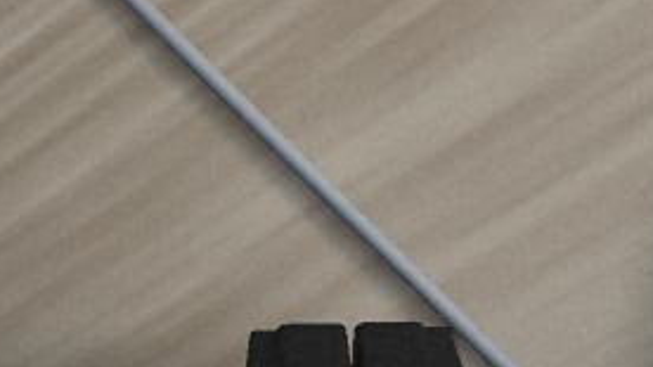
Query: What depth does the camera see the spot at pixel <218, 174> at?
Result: 5.6 inches
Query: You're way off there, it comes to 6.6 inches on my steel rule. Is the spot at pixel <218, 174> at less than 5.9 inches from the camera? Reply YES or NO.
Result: NO
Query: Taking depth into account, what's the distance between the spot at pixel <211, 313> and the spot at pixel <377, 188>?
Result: 1.6 inches
